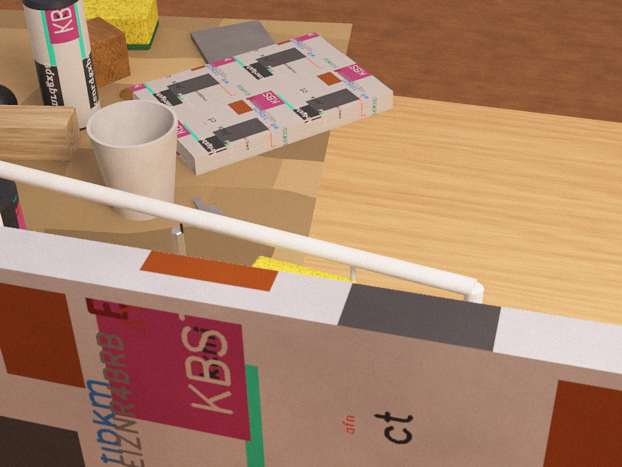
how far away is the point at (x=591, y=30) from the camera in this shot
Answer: ~2550 millimeters
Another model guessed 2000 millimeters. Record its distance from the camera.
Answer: ~2550 millimeters
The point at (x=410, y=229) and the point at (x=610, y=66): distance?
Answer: ~1683 millimeters
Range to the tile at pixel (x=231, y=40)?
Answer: ~1137 millimeters
